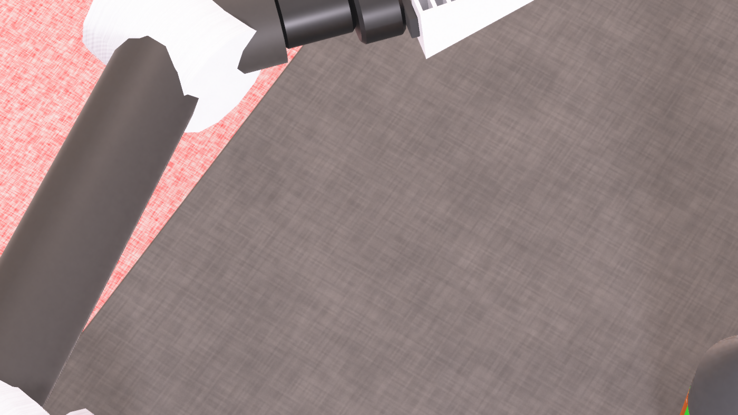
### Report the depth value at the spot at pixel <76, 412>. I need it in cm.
about 142 cm

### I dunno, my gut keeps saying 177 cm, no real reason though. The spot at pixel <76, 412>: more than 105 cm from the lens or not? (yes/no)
yes

